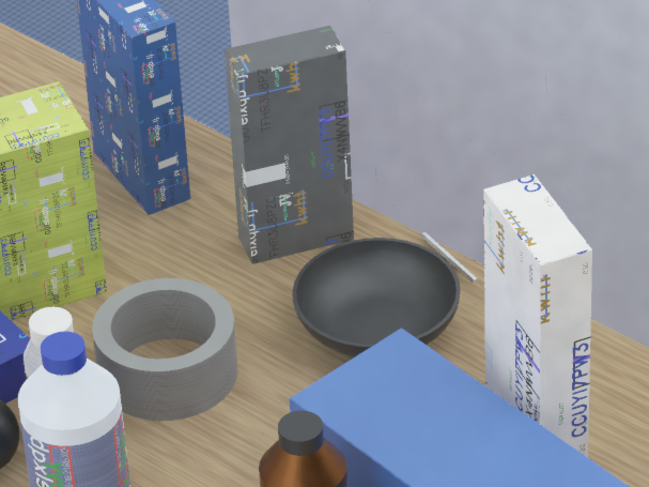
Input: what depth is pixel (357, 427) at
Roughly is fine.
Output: 2.1 meters
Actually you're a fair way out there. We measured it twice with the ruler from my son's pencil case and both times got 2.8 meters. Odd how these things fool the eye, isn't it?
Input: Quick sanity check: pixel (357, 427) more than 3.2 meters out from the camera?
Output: no
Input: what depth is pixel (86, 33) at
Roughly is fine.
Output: 3.1 meters
